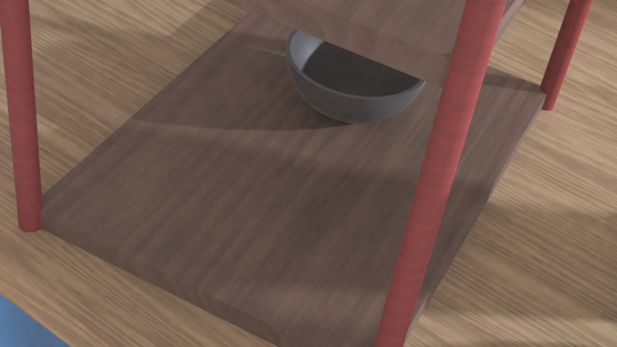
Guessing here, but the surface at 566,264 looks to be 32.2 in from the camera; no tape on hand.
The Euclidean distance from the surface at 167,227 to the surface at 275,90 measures 6.7 in.
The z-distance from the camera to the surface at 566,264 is 27.4 in.
